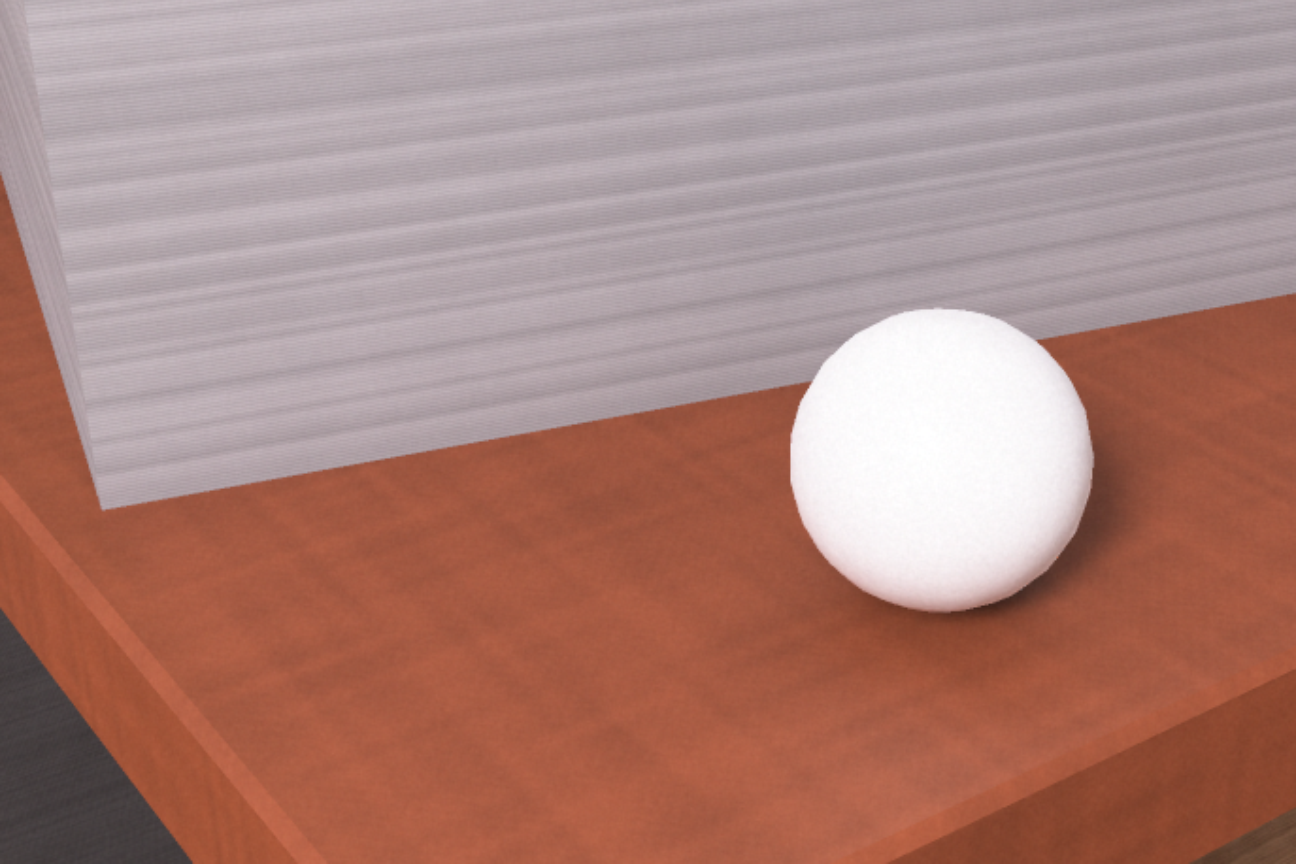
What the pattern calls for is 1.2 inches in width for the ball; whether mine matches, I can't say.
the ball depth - 11.2 inches.
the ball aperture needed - 1.6 inches.
